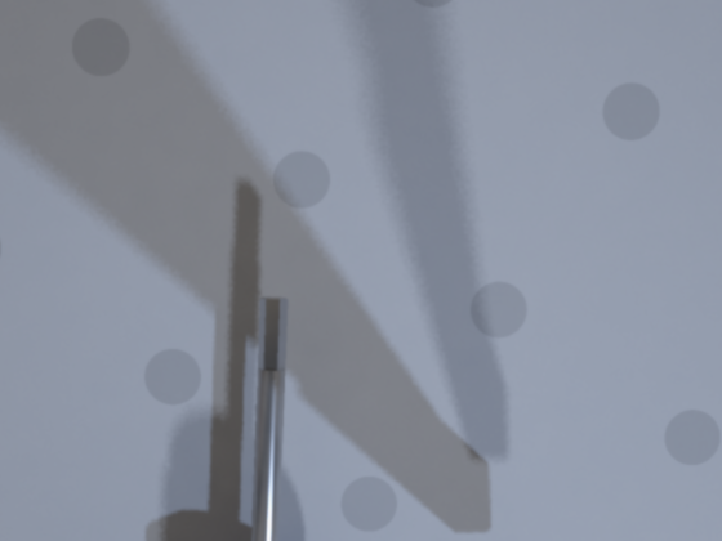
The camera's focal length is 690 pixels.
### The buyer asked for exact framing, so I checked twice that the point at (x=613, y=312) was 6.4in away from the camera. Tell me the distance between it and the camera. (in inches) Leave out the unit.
6.4

